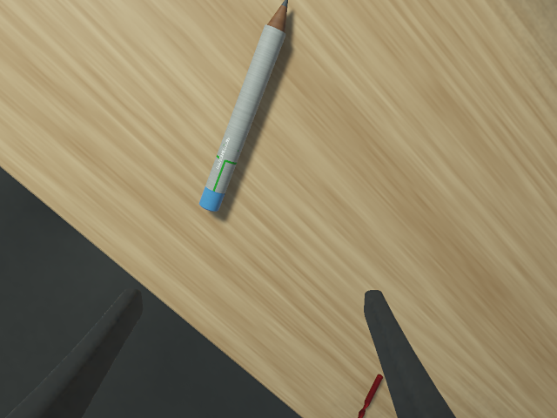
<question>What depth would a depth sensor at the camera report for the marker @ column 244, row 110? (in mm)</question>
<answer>Approximately 283 mm</answer>
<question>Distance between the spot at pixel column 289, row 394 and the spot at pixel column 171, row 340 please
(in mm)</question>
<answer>Approximately 662 mm</answer>
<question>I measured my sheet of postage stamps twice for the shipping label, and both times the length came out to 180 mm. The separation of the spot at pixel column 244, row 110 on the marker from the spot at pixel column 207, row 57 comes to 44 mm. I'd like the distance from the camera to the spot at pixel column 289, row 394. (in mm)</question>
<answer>Approximately 362 mm</answer>
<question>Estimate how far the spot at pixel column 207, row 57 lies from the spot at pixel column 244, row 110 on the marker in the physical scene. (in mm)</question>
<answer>44 mm</answer>
